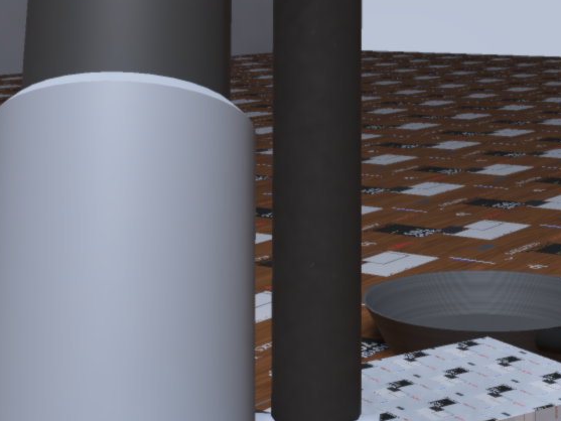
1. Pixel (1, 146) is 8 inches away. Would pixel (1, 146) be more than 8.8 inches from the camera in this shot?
no
